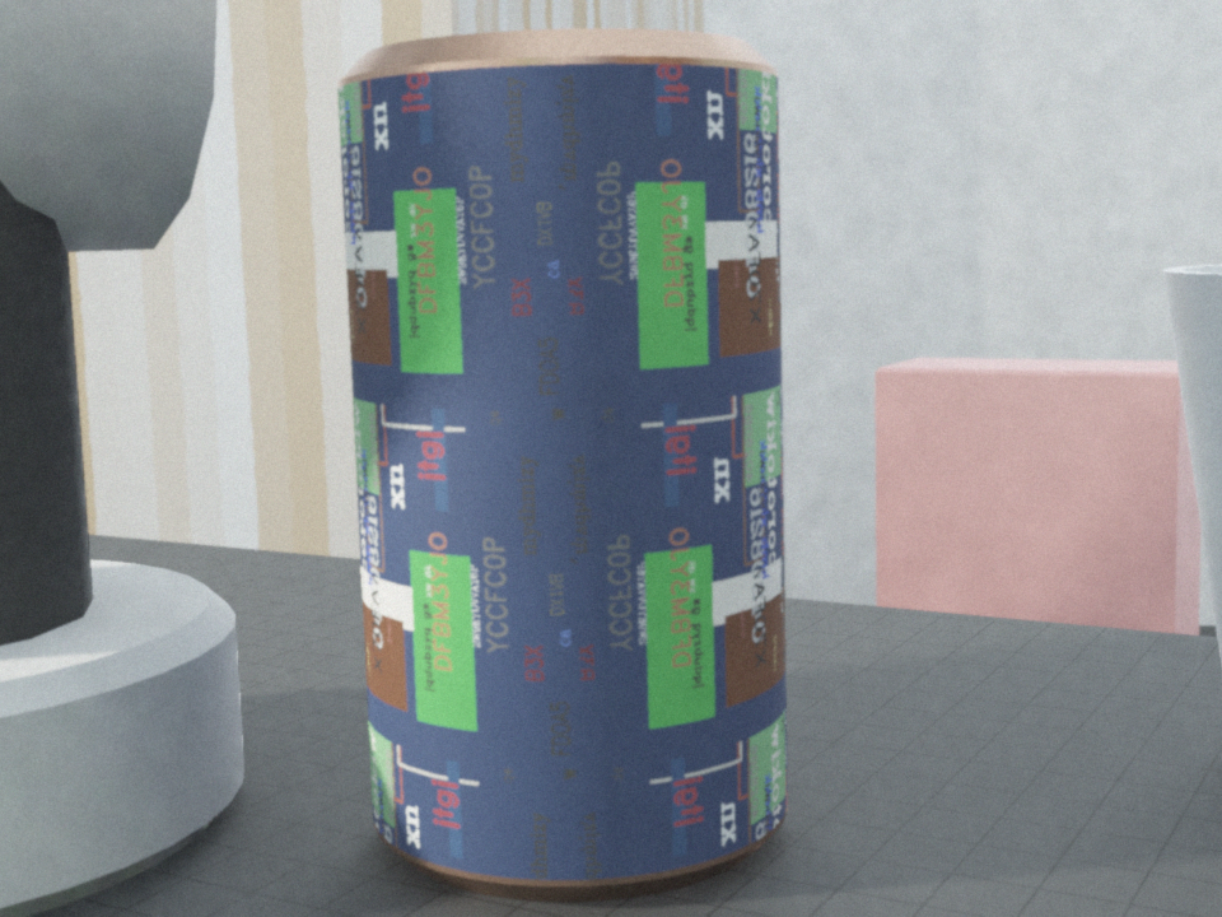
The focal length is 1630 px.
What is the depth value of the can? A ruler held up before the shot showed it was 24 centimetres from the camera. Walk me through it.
Distance from the camera = 24.0 cm (given)
There's nothing to calculate: the depth is 24.0 cm.
